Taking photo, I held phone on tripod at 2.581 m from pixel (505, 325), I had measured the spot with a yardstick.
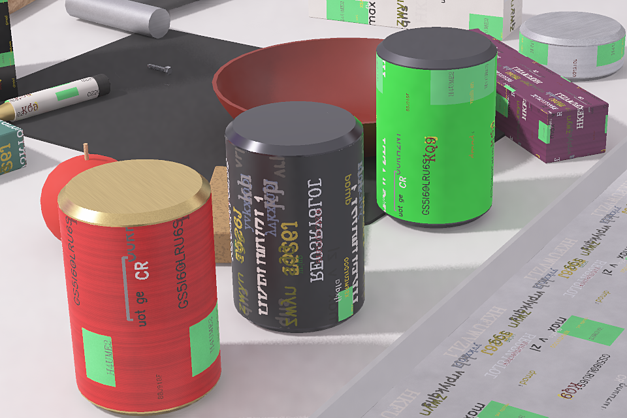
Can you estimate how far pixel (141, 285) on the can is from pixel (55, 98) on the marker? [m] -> 0.528 m
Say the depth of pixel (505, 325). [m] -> 2.581 m
